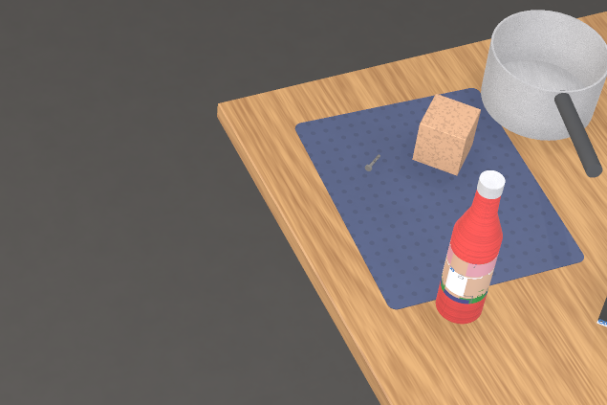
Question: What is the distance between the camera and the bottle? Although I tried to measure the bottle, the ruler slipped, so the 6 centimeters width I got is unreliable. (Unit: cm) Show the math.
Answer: Physical size ≈ 5.9 cm
Endpoints: (450, 240), (498, 253)
Size in pixels = √((498 − 450)² + (253 − 240)²) = 50 px
Focal length ≈ 1560 px
Distance = focal length × physical size / size in pixels = 1560 × 5.9 / 50 = 184.1 cm
